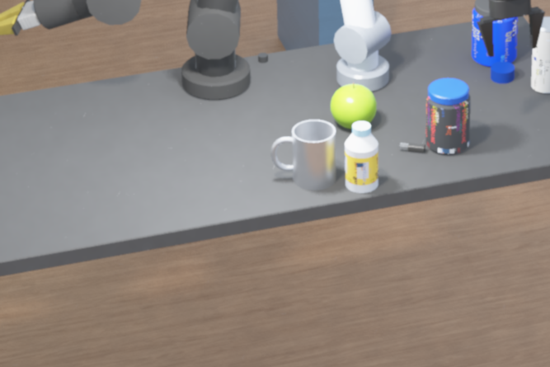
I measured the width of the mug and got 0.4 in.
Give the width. That 0.4 in doesn't fit this picture. I'd estimate 0.4 feet.
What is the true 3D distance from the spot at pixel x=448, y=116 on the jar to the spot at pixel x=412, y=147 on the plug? approx. 0.3 feet
